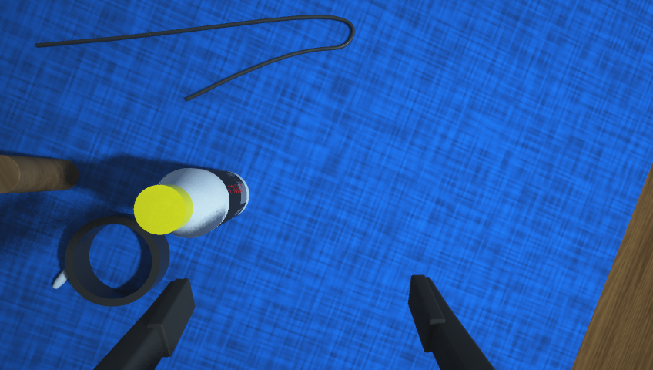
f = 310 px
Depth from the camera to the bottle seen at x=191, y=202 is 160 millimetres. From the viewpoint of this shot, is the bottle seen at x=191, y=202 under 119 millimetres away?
no

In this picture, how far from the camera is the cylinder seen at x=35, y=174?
223 millimetres

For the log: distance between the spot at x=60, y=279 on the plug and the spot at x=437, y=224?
329 millimetres

